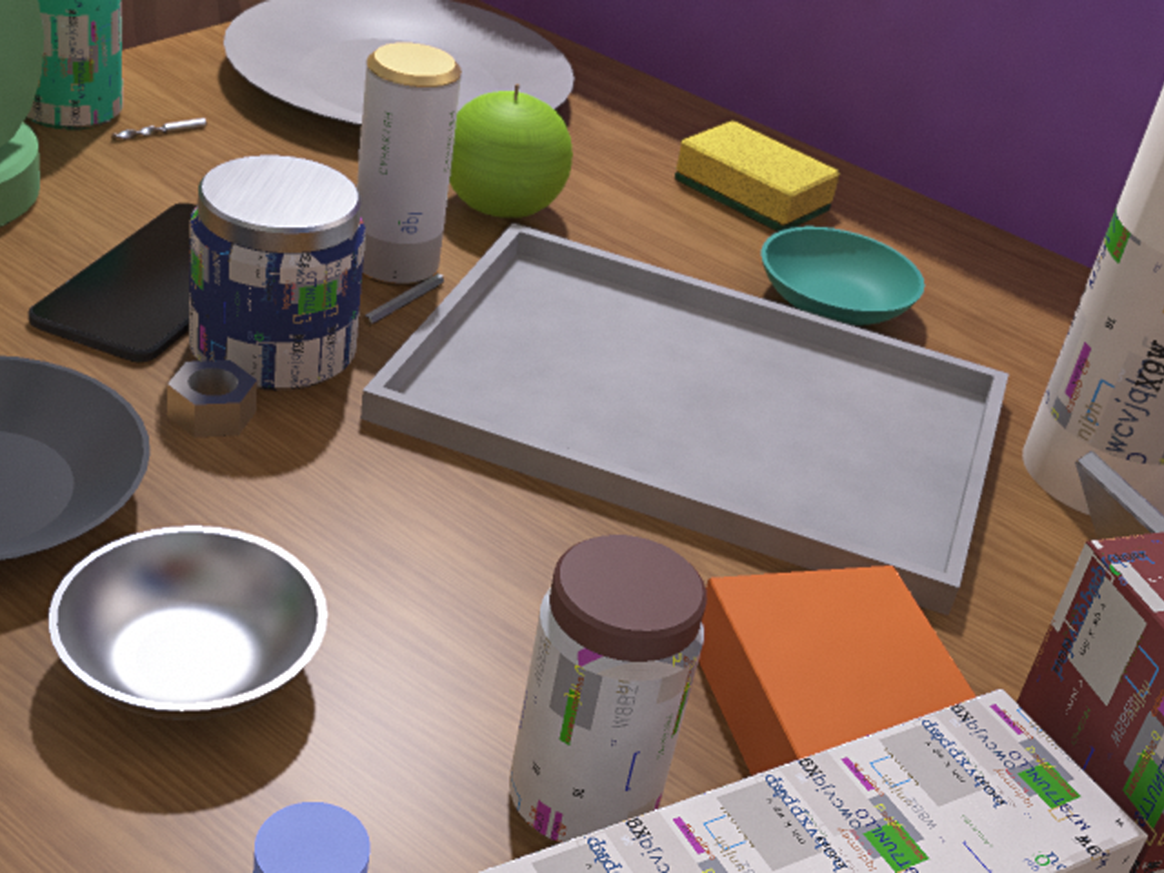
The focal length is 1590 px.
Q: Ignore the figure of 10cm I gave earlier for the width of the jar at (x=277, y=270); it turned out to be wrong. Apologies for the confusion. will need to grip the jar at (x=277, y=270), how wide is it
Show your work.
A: Depth ≈ 81.6 cm
Edges: (190, 273), (361, 273)
Apparent size = 361 - 190 = 171 px
True size = depth * apparent size / focal length = 81.6 * 171 / 1590 = 8.8 cm
